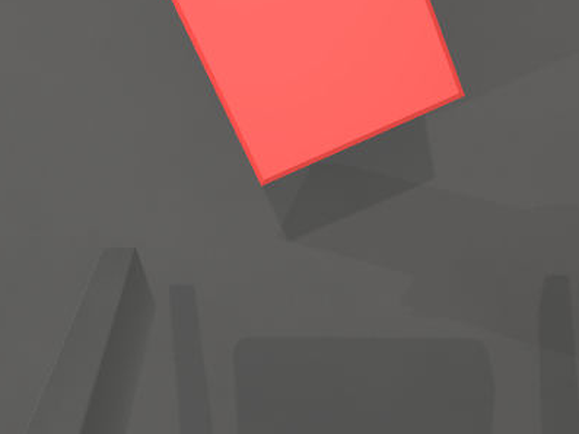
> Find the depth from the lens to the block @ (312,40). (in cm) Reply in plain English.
8.2 cm, roughly.
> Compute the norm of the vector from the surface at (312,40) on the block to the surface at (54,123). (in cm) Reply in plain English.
Somewhere around 6.6 cm.
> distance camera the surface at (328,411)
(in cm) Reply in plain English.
13.8 cm from the camera.
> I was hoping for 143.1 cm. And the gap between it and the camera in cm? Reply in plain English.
13.8 cm from the camera.
